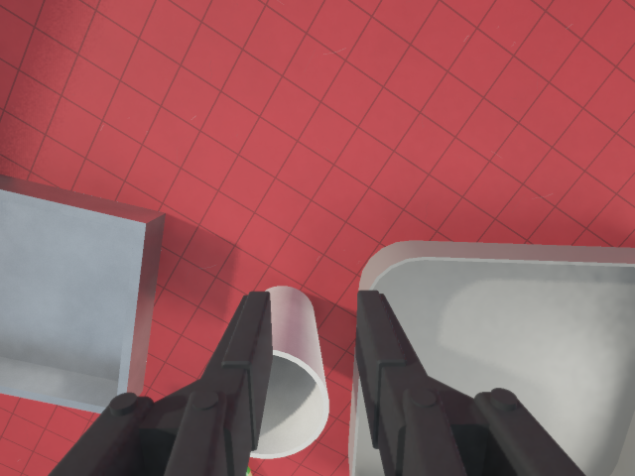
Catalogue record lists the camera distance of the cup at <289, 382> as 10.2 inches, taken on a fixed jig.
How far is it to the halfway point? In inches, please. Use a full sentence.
It works out to 5.1 inches.
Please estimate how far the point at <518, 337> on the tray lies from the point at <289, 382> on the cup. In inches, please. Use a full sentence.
Taking depth into account, the point at <518, 337> on the tray and the point at <289, 382> on the cup are 7.4 inches apart.
